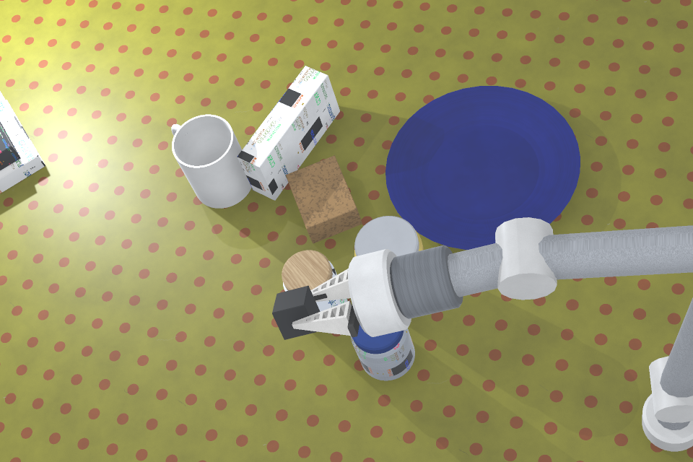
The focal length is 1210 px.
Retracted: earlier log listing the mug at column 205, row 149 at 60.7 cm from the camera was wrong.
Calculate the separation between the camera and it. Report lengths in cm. 173.1 cm
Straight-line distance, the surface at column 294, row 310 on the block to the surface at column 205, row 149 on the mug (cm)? 60.9 cm
